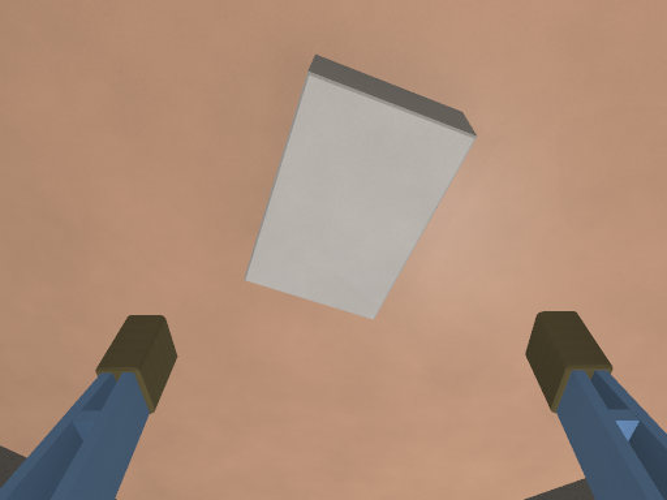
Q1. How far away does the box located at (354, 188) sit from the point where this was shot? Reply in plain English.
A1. Around 15.2cm.

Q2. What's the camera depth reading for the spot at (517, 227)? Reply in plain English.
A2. Roughly 18.8cm from the viewpoint.

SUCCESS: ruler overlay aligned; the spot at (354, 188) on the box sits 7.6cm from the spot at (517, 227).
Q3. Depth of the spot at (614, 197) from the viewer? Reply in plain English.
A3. That's 16.8cm.

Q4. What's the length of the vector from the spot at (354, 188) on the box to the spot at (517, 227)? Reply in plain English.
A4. 7.6cm

